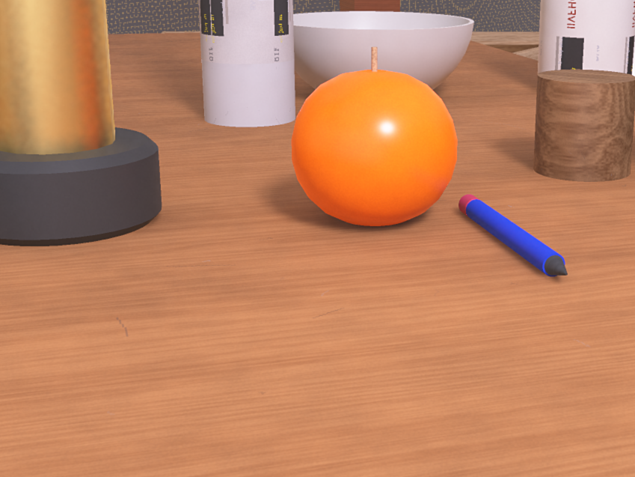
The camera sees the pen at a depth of 429mm.
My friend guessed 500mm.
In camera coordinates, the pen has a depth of 429mm.
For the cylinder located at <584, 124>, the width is 50mm.
